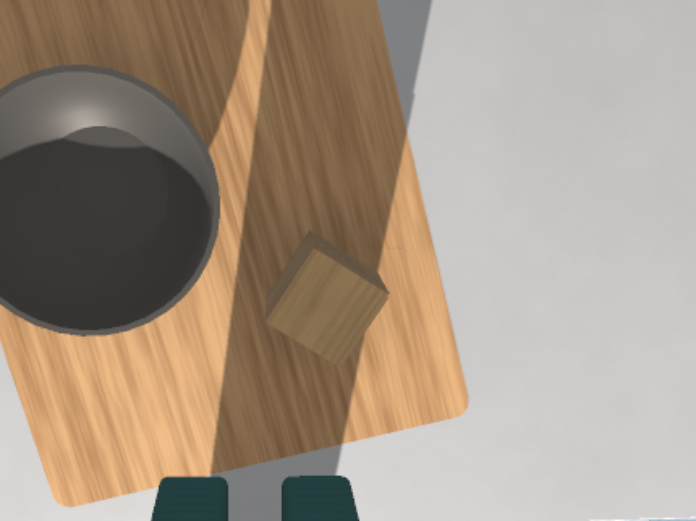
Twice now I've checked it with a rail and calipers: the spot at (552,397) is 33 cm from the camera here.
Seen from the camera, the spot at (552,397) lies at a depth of 33 cm.
